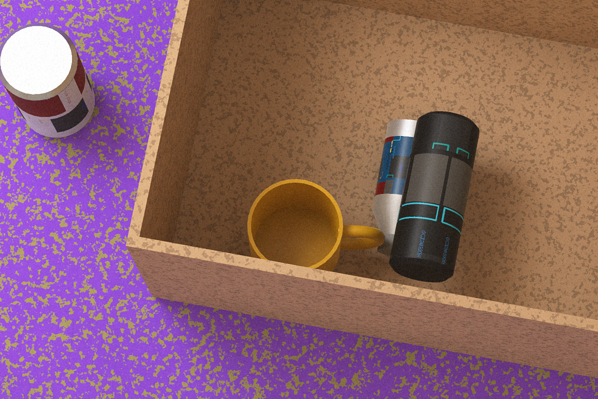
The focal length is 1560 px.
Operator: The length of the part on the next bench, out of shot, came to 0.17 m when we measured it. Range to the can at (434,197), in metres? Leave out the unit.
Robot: 1.25
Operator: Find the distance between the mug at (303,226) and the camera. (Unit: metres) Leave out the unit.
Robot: 1.35
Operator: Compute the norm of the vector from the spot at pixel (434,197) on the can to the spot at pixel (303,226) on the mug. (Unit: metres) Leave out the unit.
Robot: 0.14
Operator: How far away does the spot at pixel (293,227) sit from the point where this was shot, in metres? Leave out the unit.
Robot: 1.35
